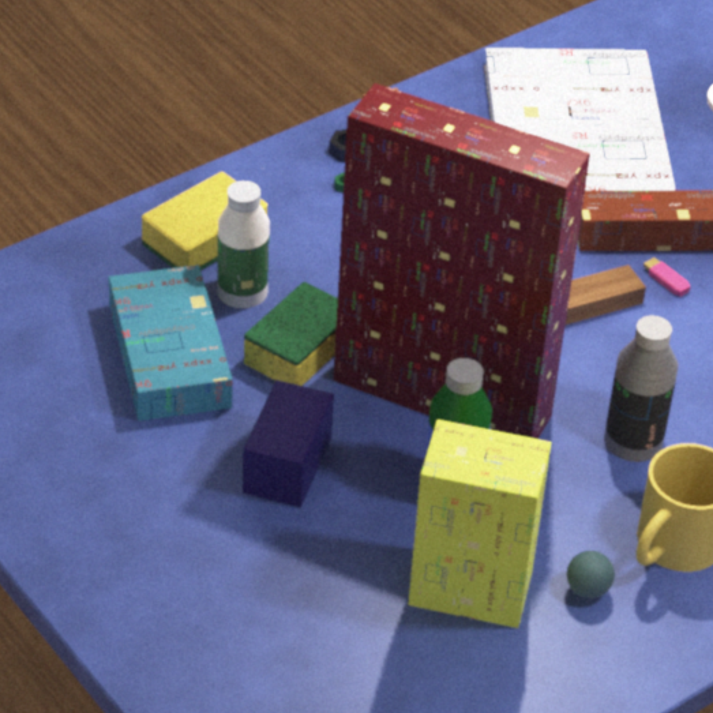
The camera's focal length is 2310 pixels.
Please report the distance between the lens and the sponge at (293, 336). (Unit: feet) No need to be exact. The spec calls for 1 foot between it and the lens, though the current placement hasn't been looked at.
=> 7
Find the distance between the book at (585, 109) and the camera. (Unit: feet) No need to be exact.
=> 8
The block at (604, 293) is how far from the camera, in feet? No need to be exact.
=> 7
